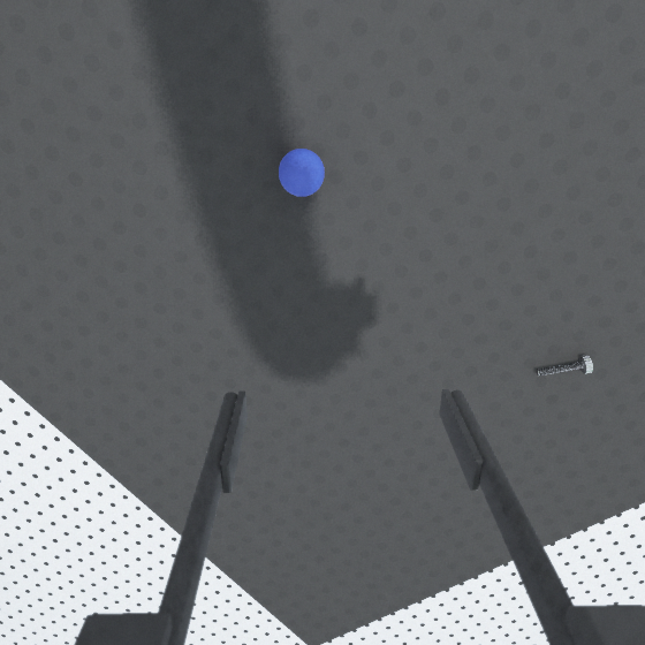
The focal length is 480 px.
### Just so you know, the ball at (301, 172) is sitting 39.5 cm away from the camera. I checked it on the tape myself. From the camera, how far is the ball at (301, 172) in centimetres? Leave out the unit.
39.5

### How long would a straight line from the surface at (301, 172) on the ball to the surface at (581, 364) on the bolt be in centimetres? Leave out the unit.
34.6

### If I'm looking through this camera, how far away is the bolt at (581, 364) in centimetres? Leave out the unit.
49.5

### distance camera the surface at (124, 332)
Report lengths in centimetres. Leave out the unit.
50.5

